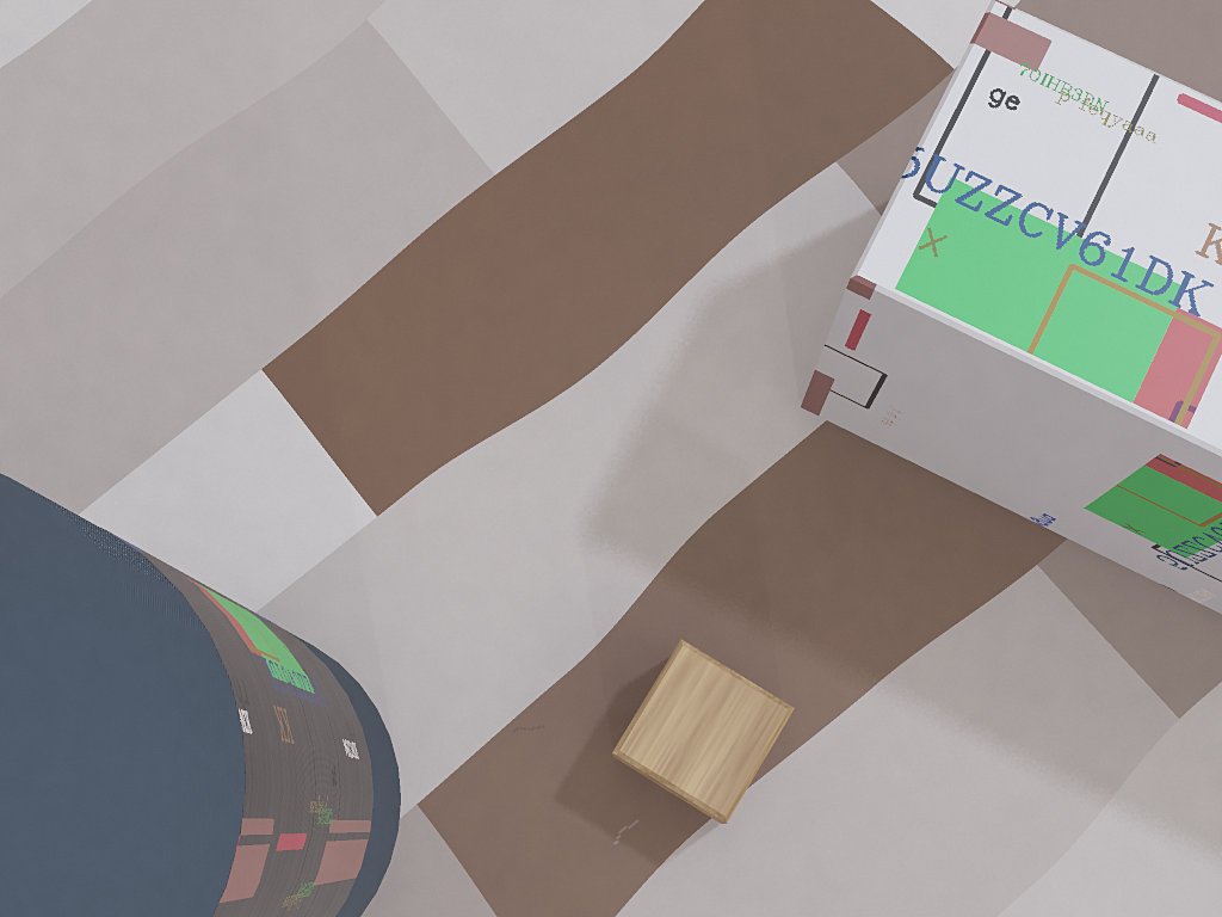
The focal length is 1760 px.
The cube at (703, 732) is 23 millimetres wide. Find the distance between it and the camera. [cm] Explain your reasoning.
Real span = 2.3 cm (given)
Endpoints: (646, 698), (759, 767)
Span in pixels = sqrt((759 - 646)**2 + (767 - 698)**2) = 132 px
Distance = focal length * real span / span in pixels = 1760 * 2.3 / 132 = 30.7 cm
